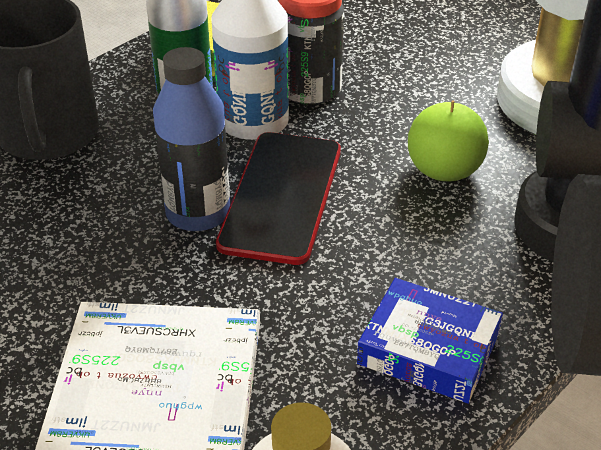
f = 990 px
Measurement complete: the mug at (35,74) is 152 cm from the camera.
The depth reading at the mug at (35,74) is 152 cm.
